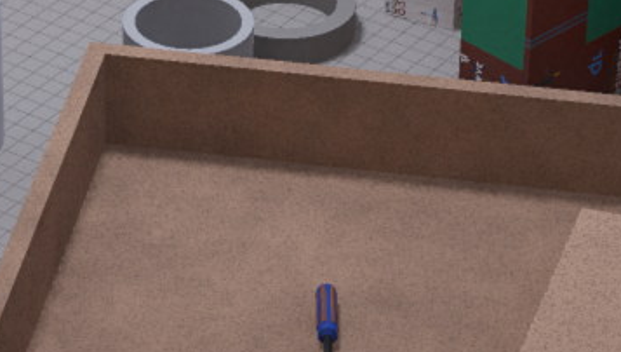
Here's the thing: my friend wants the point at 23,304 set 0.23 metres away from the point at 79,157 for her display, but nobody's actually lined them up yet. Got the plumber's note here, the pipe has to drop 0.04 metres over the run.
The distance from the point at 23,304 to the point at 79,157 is 0.17 metres.
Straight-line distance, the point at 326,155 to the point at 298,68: 0.07 metres.
